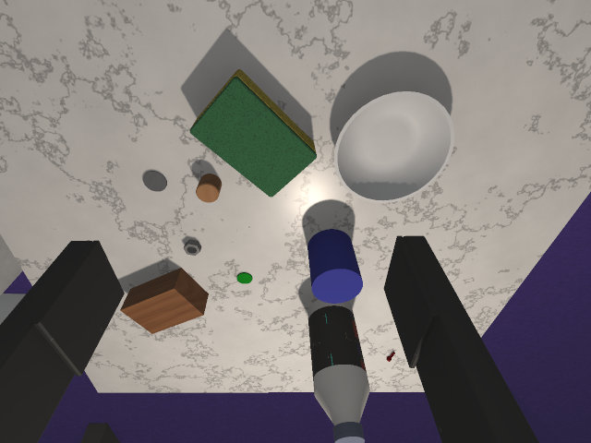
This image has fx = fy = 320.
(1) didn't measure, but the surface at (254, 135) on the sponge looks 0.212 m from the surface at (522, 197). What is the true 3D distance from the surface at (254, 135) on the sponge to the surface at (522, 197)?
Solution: 0.29 m
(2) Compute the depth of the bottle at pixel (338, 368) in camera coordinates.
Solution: 0.343 m
